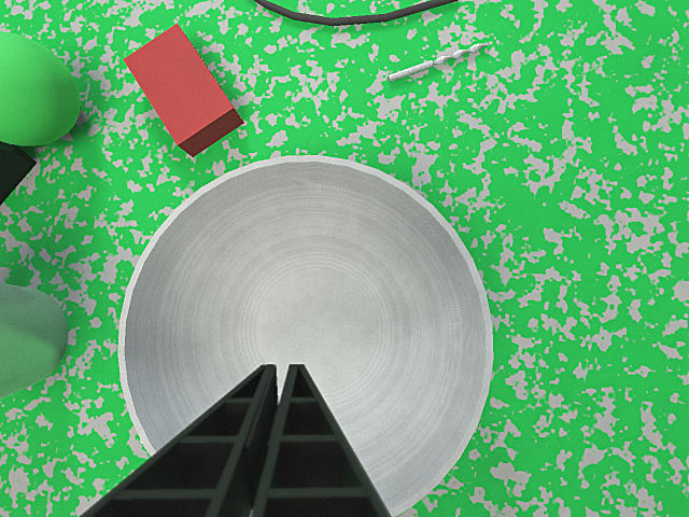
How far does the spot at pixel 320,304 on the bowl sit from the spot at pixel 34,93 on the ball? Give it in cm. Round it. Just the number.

18

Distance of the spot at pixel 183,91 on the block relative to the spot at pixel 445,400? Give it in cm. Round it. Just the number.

21

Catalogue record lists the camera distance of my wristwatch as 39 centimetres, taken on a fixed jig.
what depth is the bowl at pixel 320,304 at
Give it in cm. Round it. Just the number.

22

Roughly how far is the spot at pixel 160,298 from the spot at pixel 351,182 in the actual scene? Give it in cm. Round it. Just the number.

11

